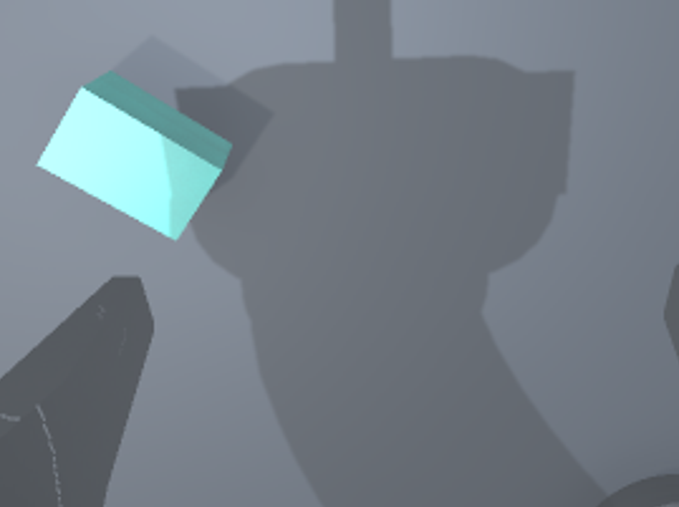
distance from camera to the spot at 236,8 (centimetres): 24.4
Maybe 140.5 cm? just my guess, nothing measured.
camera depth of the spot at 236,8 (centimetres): 24.4
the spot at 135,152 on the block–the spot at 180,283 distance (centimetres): 7.4
